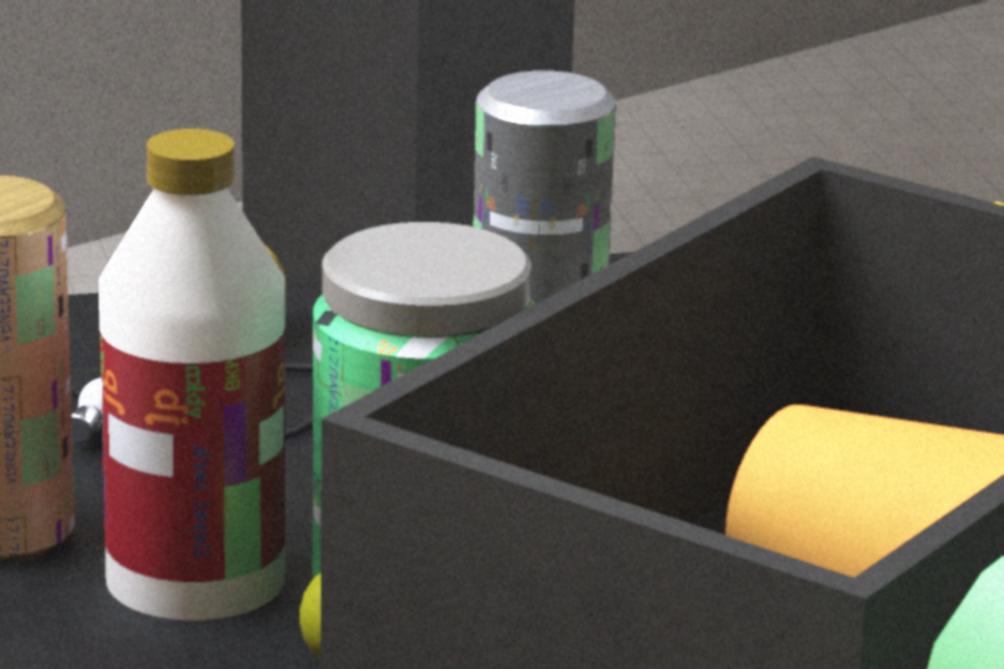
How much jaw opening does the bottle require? 0.2 ft
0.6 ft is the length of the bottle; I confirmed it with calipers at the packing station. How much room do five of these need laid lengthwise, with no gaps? 3 ft
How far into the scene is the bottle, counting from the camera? 4.4 ft
